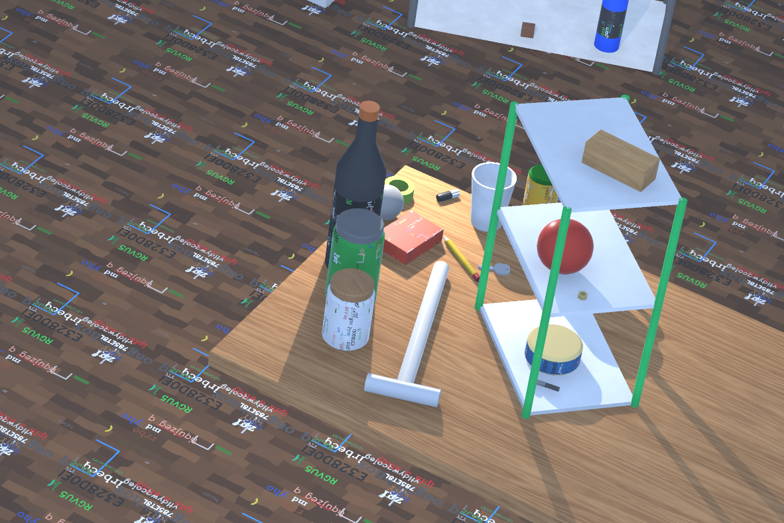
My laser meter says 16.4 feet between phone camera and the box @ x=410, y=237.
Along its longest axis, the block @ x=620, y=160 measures 0.5 feet.
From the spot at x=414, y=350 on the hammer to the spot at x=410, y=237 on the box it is 1.1 feet.
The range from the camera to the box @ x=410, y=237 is 16.4 feet.
